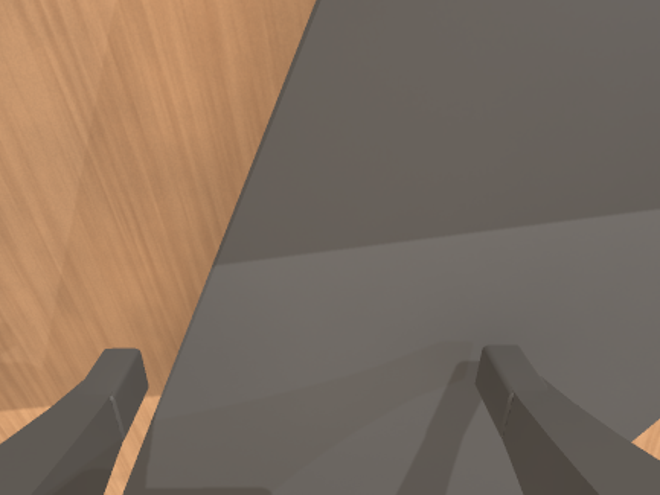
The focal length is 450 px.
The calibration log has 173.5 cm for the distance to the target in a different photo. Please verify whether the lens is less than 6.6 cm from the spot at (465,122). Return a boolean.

False

